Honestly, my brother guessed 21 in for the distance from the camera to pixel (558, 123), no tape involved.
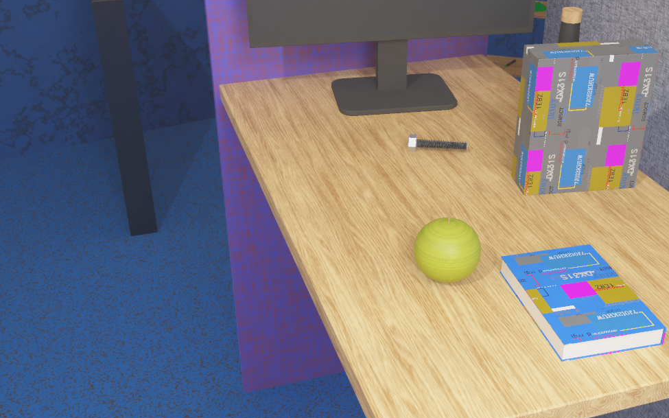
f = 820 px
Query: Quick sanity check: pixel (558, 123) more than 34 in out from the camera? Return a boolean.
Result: True
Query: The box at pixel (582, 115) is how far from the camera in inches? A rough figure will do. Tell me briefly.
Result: Somewhere near 46 in.
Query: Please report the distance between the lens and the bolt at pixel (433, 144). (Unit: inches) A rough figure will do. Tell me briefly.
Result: Roughly 53 in from the viewpoint.
